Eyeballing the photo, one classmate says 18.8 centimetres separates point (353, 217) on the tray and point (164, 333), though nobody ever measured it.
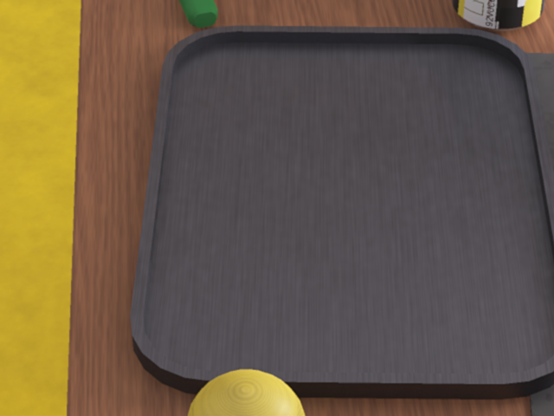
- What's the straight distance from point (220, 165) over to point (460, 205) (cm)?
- 14.2 centimetres.
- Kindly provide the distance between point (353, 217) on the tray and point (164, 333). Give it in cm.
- 13.5 centimetres.
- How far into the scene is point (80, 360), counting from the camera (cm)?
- 78.6 centimetres.
